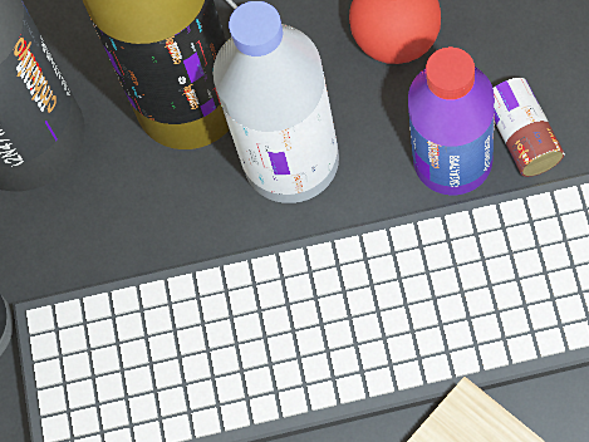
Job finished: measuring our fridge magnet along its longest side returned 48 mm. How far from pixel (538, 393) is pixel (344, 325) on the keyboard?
It comes to 134 mm.
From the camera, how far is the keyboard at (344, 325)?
Close to 974 mm.
